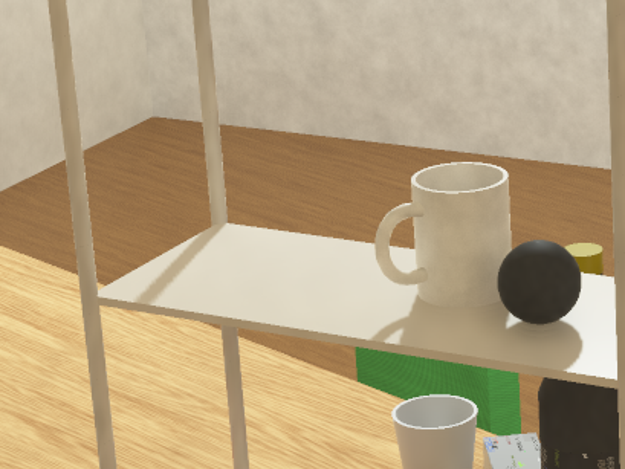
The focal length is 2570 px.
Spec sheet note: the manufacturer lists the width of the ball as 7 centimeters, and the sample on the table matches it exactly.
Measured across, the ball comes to 7 centimeters.
